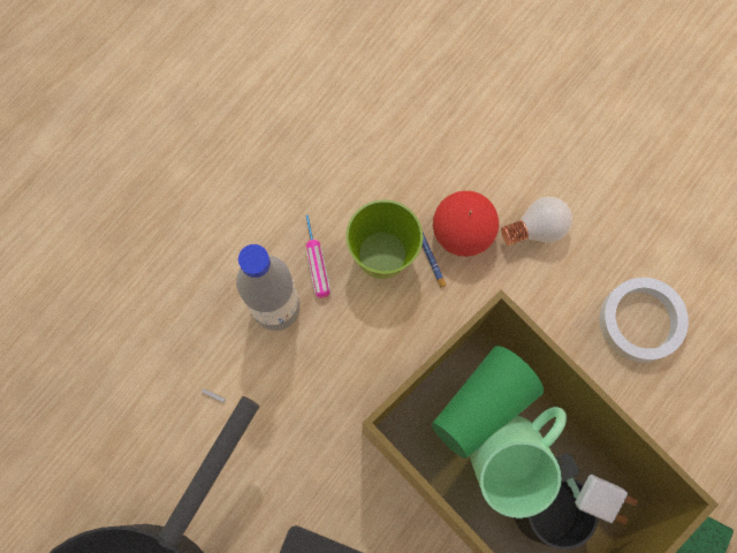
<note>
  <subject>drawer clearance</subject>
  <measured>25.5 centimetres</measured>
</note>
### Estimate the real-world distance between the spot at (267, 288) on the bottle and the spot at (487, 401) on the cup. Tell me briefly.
approx 25.4 centimetres

